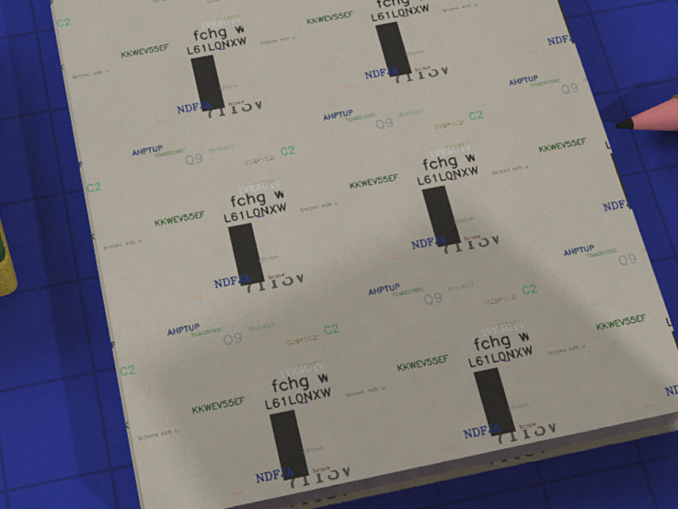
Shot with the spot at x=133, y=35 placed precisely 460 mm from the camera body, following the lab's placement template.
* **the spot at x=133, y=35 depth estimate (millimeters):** 460
